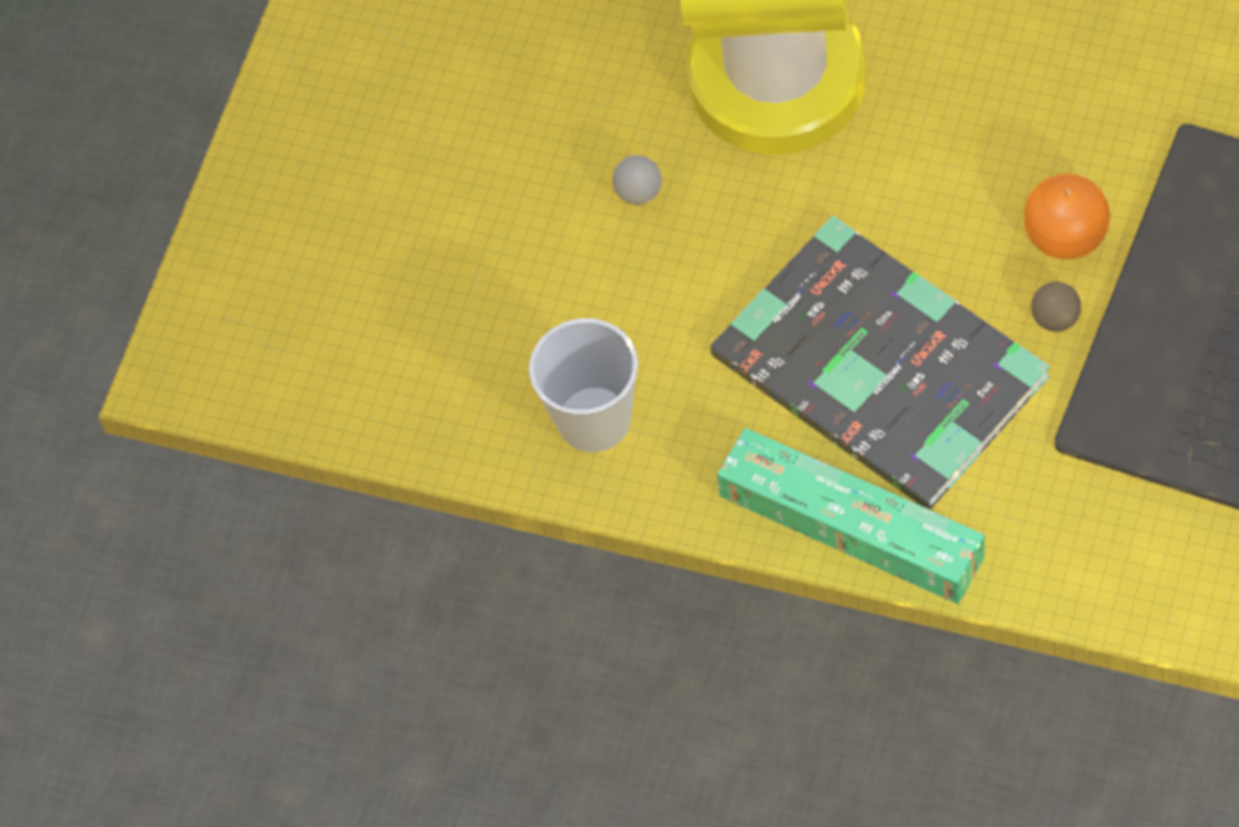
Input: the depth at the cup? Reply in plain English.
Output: The distance between the lens and the cup is 3.23 m.
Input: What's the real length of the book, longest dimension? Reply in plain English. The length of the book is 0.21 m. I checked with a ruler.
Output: The overall length of the book works out to 0.21 m.
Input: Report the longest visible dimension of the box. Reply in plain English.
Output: The span of the box along its longest direction is 0.2 m.
